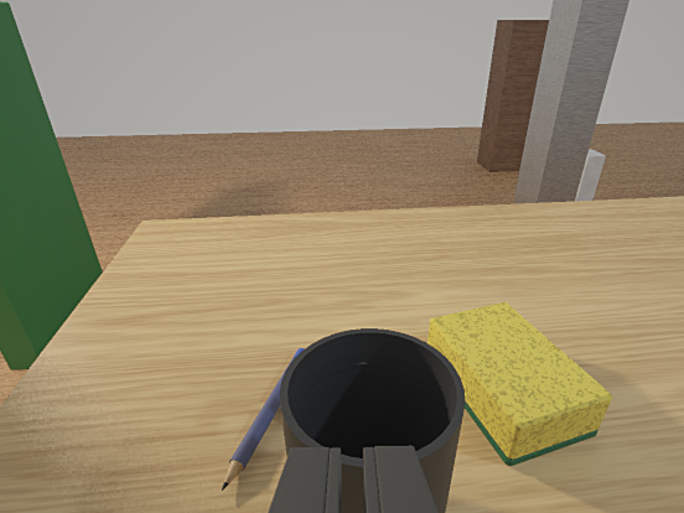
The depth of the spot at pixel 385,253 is 50 cm.
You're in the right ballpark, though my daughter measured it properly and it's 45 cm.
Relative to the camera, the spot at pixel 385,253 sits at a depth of 45 cm.
